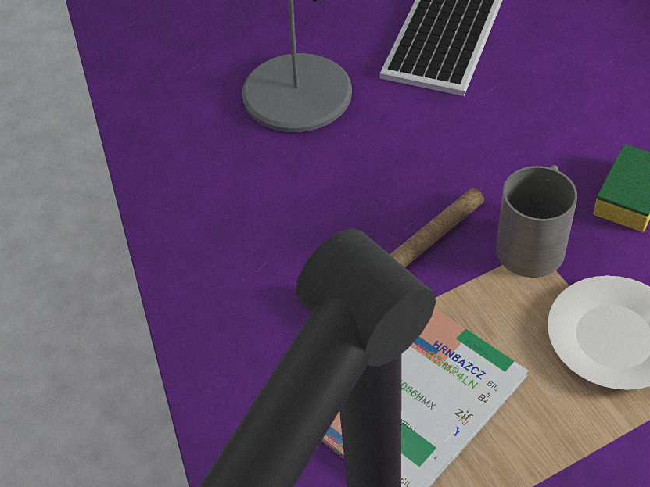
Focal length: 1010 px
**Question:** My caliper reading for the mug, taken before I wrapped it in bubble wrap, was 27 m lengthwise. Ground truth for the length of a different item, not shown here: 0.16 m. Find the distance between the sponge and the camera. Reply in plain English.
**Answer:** Somewhere near 1.31 m.

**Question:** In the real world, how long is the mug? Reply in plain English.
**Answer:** I think there's been a mix-up: it looks like 0.14 m, not 27 m.

